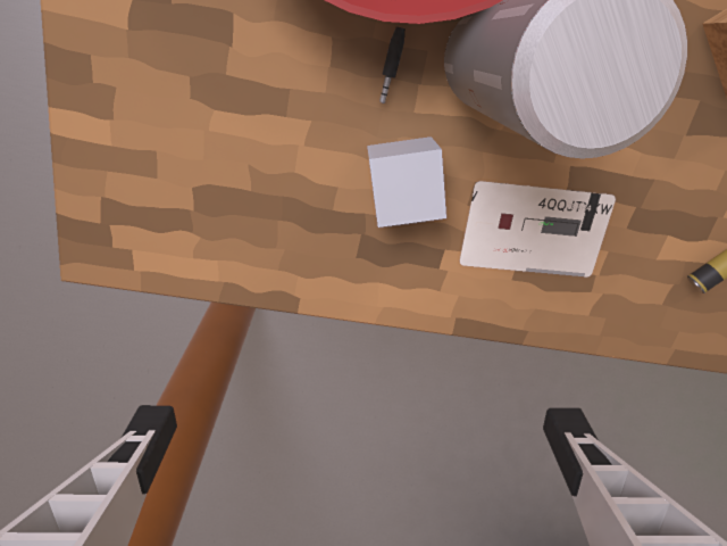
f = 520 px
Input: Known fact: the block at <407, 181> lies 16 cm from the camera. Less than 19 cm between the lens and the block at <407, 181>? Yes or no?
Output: Yes
